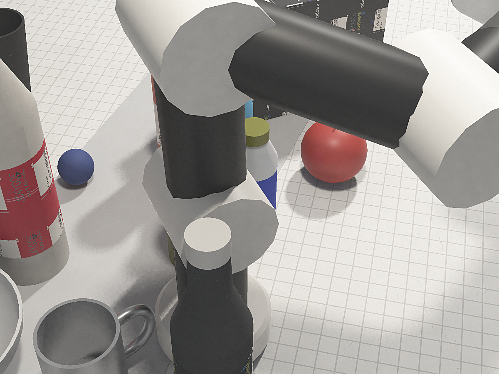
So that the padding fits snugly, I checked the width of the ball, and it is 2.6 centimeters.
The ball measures 2.6 centimeters across.
